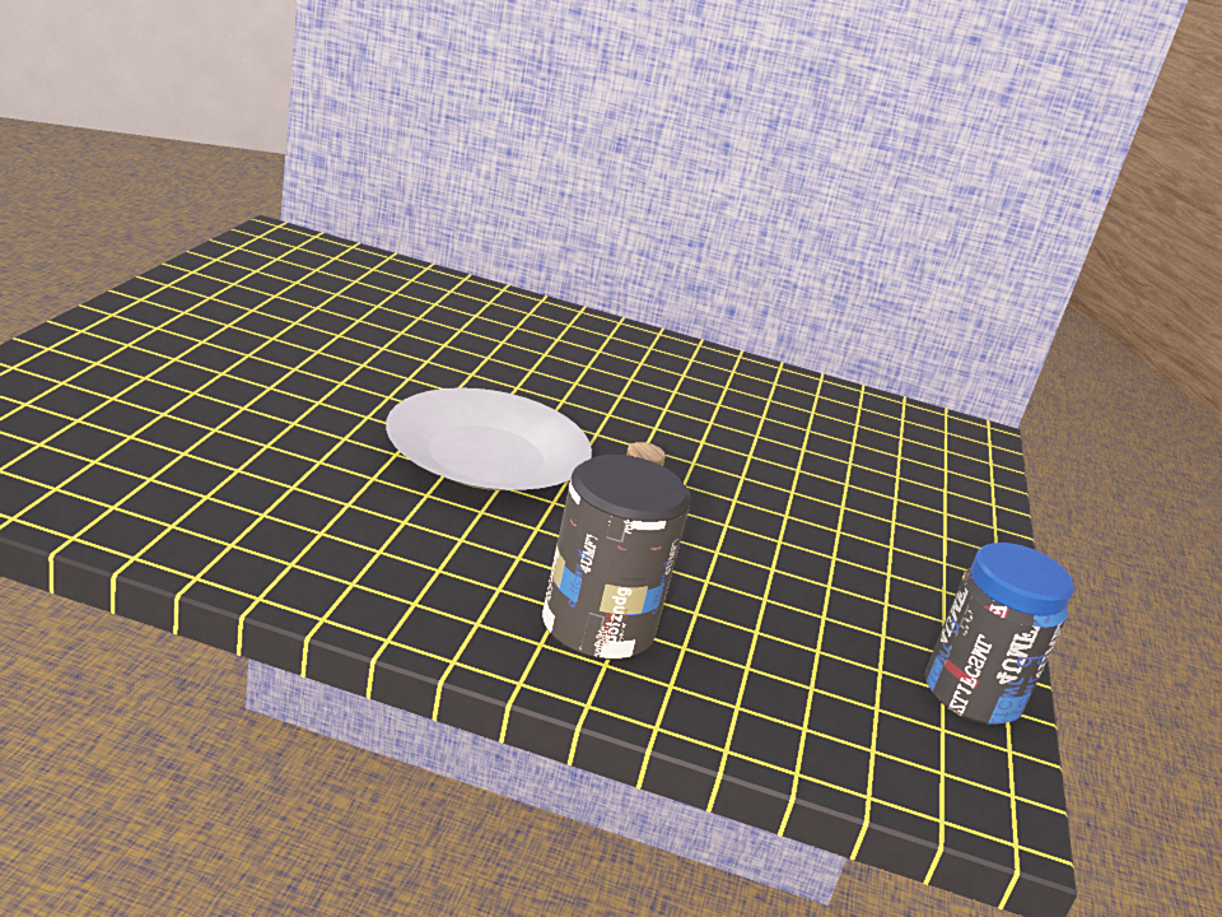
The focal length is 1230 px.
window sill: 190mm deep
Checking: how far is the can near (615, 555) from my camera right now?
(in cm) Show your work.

True size ≈ 7.0 cm
Opposite edges: (558, 543), (670, 571)
Size in pixels = √((670 − 558)² + (571 − 543)²) = 115 px
Distance from the camera = focal length × true size / size in pixels = 1230 × 7.0 / 115 = 74.9 cm
